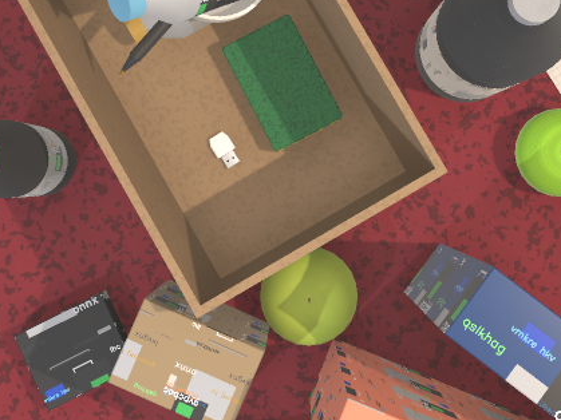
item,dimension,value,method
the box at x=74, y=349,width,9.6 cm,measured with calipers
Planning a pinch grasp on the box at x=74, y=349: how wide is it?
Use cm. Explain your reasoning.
Real size ~ 9.6 cm (as stated)
So the width is 9.6 cm.
